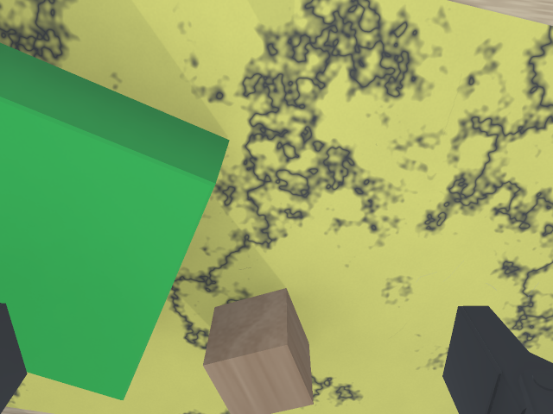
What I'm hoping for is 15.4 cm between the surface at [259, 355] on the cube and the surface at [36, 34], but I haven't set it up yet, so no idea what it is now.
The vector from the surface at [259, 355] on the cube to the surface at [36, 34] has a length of 12.4 cm.
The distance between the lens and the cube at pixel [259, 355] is 15.3 cm.
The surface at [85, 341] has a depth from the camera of 14.3 cm.
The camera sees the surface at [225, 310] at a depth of 17.8 cm.
